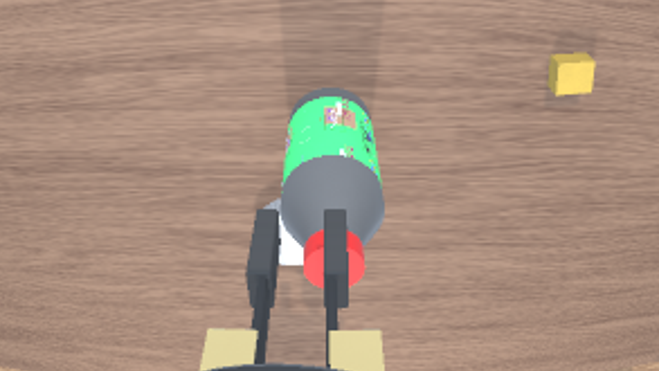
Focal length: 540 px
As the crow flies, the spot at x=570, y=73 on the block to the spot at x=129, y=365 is 20.5 inches.
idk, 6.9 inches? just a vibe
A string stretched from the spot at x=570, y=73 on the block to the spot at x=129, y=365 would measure 20.5 inches.
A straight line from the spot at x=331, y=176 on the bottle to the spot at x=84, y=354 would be 16.8 inches long.
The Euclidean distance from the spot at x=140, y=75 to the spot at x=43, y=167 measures 5 inches.
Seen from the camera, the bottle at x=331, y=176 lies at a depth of 10.9 inches.
